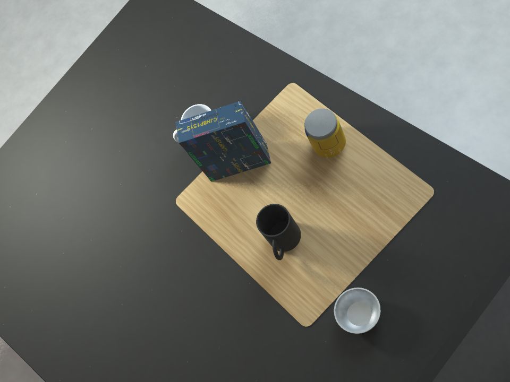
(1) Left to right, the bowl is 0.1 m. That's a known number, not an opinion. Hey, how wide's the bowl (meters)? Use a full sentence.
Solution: Width-wise, the bowl comes in at 0.1 m.
